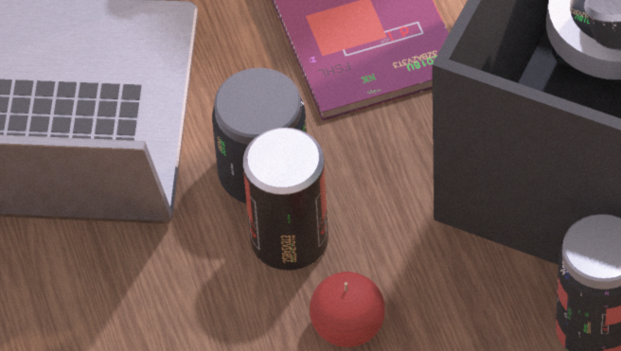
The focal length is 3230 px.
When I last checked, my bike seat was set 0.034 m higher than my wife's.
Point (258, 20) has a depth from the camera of 2.86 m.
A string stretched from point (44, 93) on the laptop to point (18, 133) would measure 0.05 m.
